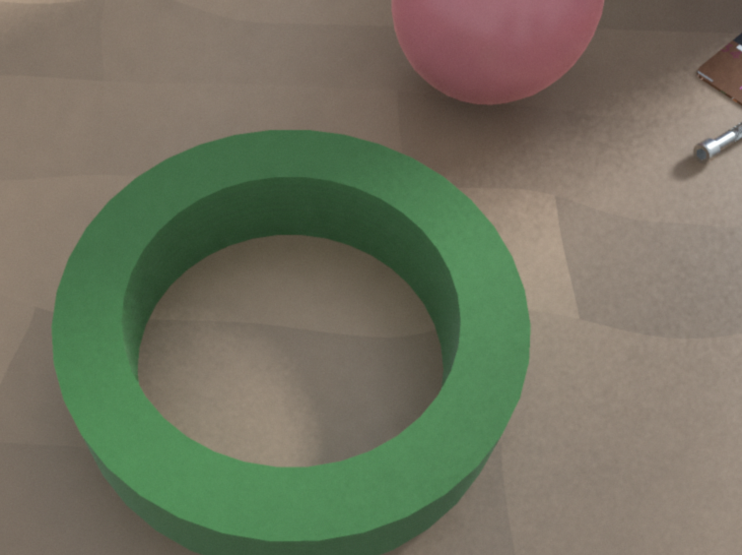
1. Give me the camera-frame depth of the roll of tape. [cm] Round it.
Maybe 22 cm.
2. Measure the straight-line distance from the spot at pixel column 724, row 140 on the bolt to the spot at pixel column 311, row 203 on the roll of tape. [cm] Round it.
Roughly 12 cm in a straight line.
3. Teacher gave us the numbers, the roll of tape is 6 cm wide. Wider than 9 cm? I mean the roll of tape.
no
